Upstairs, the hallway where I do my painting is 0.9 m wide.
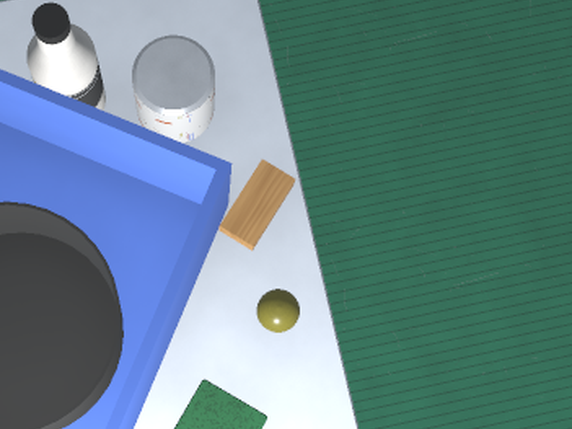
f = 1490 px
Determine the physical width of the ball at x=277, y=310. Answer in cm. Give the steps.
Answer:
Distance from the camera: about 134.7 cm
Endpoints: (256, 310), (299, 310)
Size in the image = 299 - 256 = 43 px
Actual size = distance from the camera * size in the image / focal length = 134.7 * 43 / 1490 = 3.9 cm
